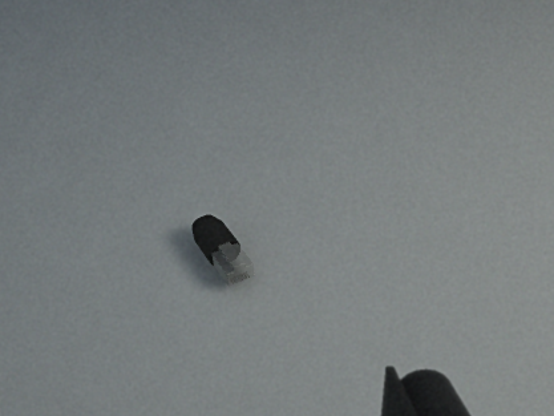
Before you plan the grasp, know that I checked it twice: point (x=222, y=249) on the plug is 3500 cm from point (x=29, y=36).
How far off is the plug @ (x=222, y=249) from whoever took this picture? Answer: 27.3 cm
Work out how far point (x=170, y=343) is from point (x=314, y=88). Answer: 19.4 cm
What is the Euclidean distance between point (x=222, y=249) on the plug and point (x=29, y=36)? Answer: Roughly 30 cm. The 3500 cm figure must have the wrong number or unit.
